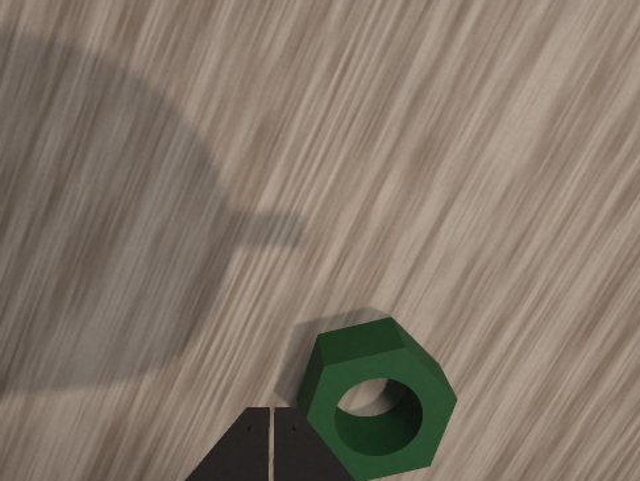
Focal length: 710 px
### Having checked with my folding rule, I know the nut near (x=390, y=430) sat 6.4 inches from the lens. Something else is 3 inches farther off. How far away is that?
9.4 inches

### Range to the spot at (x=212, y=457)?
3.5 inches

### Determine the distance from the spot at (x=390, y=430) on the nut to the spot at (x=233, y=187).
2.6 inches

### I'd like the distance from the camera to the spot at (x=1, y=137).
5.6 inches

